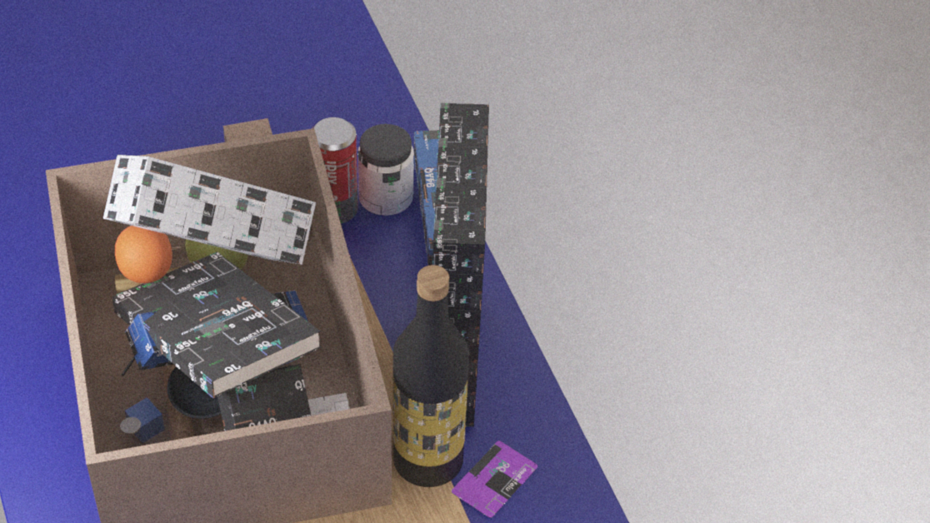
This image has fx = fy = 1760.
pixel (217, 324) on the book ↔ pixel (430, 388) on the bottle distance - 0.25 meters
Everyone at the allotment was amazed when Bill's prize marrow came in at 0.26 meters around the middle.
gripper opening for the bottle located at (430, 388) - 0.07 meters
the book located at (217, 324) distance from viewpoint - 1.84 meters
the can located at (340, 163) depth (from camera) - 2.03 meters
